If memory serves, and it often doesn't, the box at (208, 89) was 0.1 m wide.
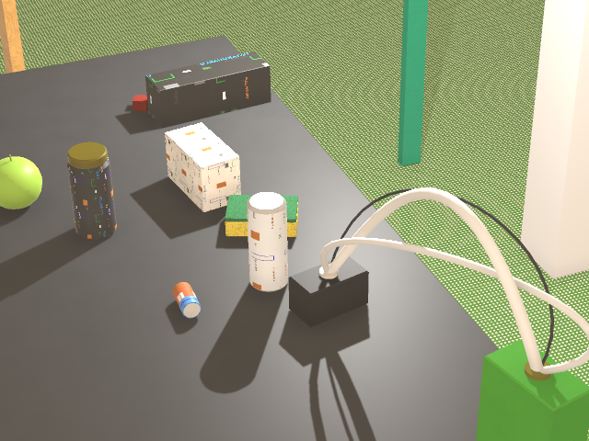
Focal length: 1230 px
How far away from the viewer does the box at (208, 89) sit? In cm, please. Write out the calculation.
Actual size ~ 9.5 cm
Edge pixels: (203, 62), (215, 115)
Apparent size = sqrt((215 - 203)**2 + (115 - 62)**2) = 54 px
Distance = focal length * actual size / apparent size = 1230 * 9.5 / 54 = 216.4 cm
